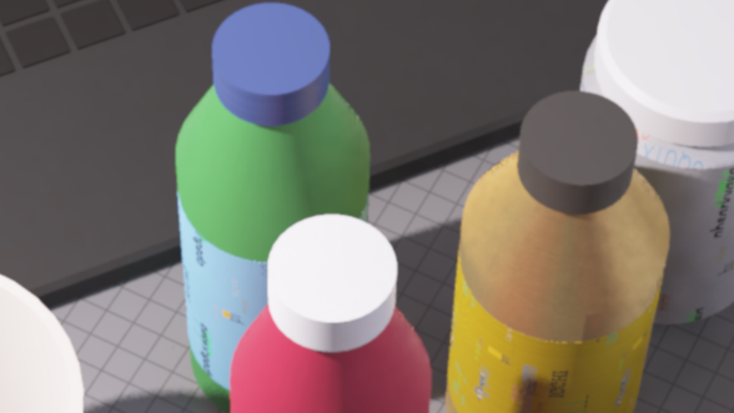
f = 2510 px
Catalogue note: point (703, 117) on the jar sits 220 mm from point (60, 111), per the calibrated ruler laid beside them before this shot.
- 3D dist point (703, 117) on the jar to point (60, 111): 220 mm.
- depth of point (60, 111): 797 mm.
